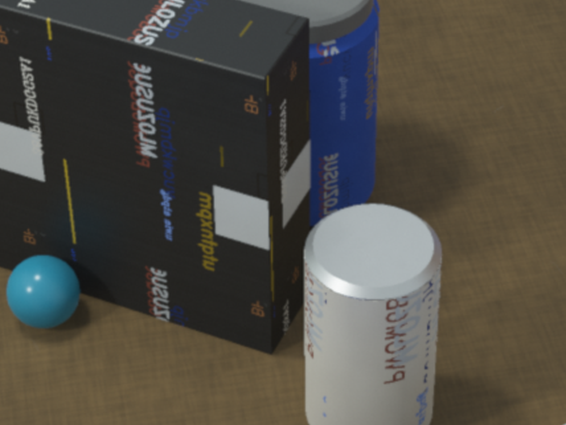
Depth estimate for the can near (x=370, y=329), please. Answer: 91.4 cm
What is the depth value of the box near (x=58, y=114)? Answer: 98.4 cm
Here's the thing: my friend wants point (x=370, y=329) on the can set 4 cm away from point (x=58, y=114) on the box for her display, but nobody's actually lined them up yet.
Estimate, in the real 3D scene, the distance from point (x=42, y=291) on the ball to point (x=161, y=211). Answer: 8.3 cm
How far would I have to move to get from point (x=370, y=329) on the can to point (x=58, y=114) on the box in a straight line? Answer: 20.2 cm
